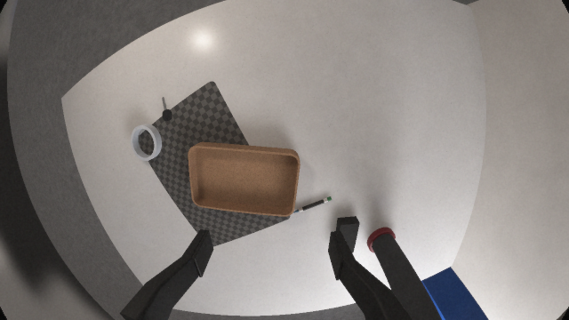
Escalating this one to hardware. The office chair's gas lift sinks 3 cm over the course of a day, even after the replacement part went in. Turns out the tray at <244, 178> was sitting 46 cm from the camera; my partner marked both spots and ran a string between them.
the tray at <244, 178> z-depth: 46 cm.
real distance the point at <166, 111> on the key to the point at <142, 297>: 44.5 cm.
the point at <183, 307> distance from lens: 67.6 cm.
